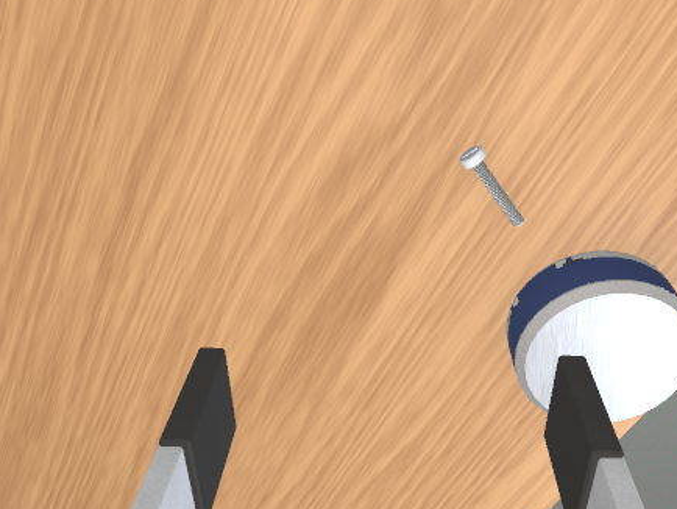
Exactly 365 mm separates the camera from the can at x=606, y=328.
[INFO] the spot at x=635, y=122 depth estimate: 349 mm
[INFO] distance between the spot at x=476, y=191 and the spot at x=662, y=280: 124 mm
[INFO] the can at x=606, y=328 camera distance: 365 mm
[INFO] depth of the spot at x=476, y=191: 378 mm
